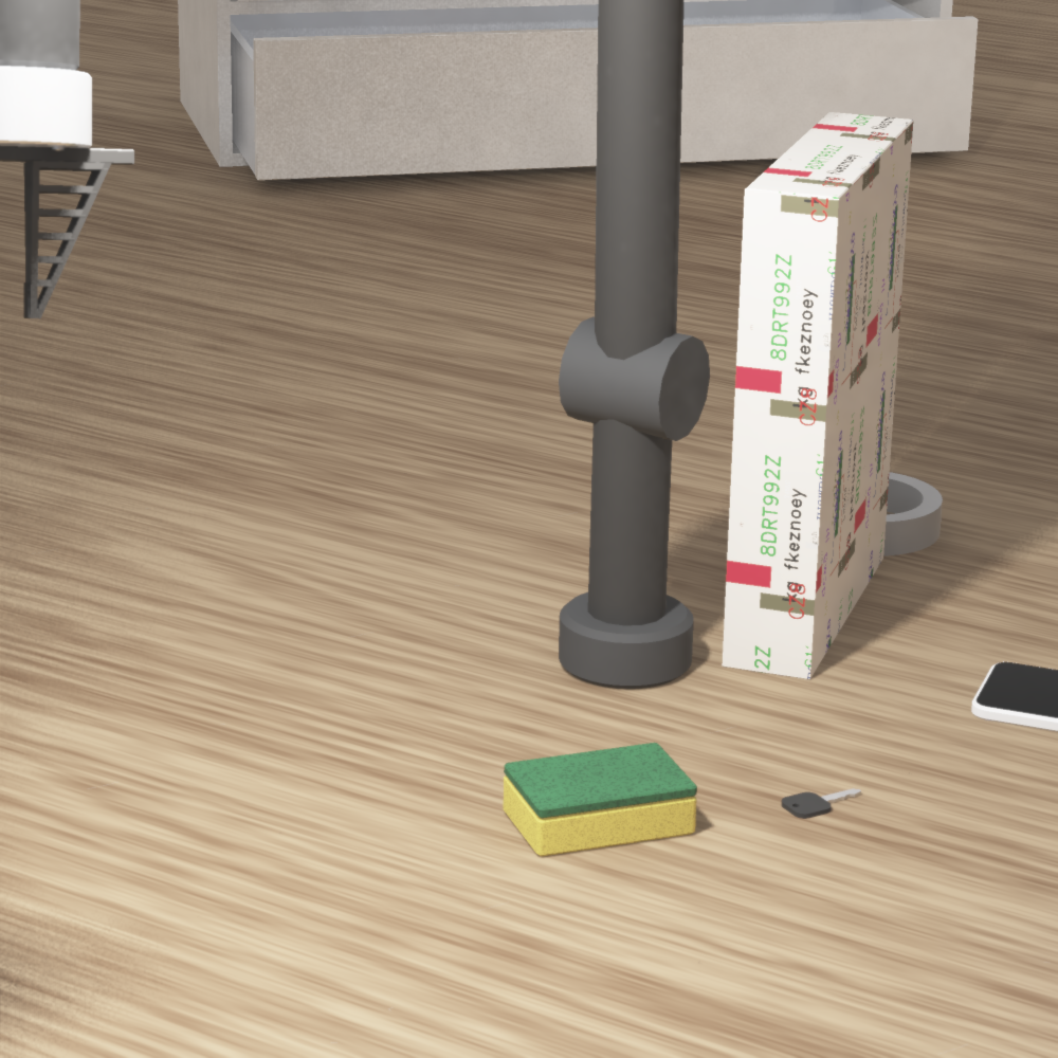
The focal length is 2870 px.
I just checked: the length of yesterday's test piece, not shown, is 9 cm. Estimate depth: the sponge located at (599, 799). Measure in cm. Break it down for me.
Real size ≈ 10.1 cm
Edge pixels: (505, 812), (695, 785)
Apparent size = √((695 − 505)² + (812 − 785)²) = 192 px
Depth = focal length × real size / apparent size = 2870 × 10.1 / 192 = 151.0 cm
